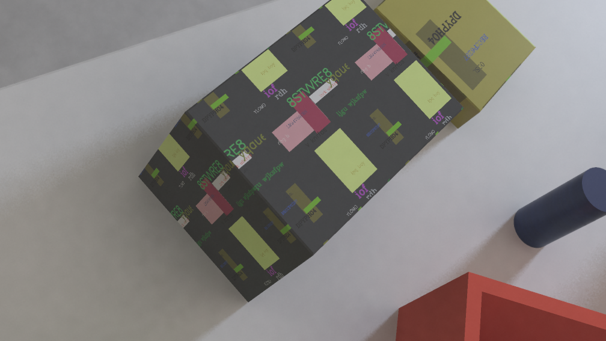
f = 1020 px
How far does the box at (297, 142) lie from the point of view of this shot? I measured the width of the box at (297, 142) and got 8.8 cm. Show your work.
True size ≈ 8.8 cm (as stated)
Opposite edges: (234, 74), (359, 208)
Size in pixels = √((359 - 234)² + (208 - 74)²) = 183 px
Depth = focal length · true size / size in pixels = 1020 · 8.8 / 183 = 49.0 cm
